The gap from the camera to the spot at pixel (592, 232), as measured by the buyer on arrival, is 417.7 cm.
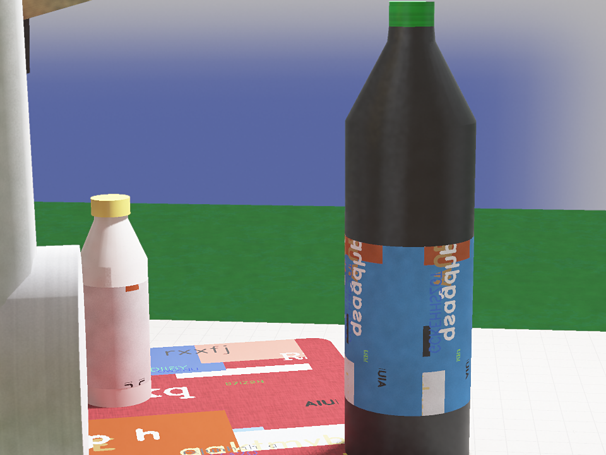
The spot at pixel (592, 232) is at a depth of 417.7 cm.
